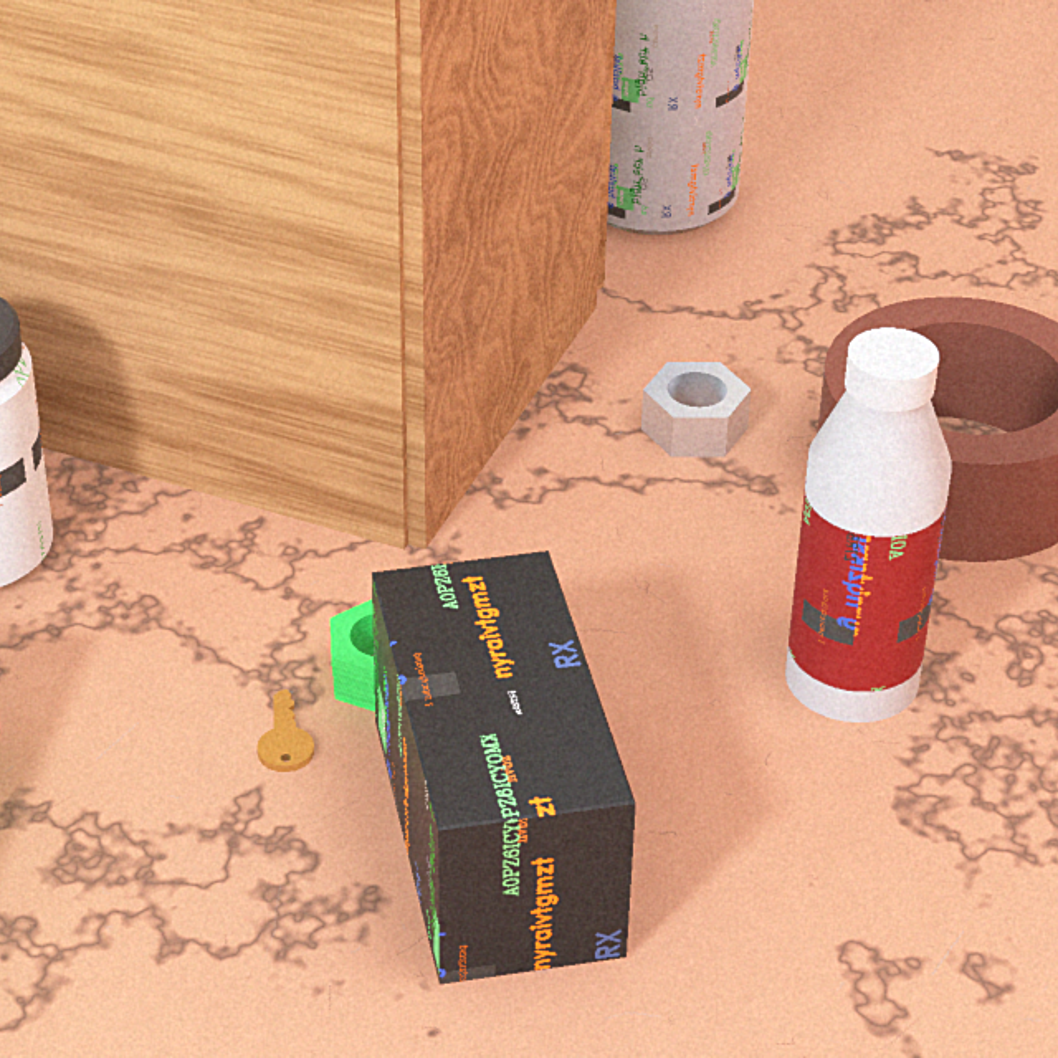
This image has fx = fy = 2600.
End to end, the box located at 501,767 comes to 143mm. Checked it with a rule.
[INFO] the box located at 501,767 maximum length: 143mm.
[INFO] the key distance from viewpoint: 929mm.
